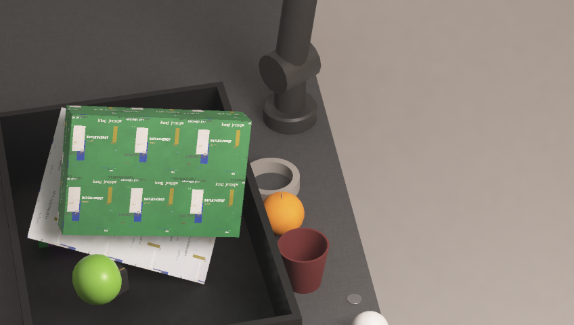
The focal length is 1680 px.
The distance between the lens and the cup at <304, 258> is 2.71 metres.
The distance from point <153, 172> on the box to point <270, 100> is 0.49 metres.
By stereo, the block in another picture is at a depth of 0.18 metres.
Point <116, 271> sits 2.59 metres from the camera.
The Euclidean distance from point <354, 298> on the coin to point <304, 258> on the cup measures 0.11 metres.
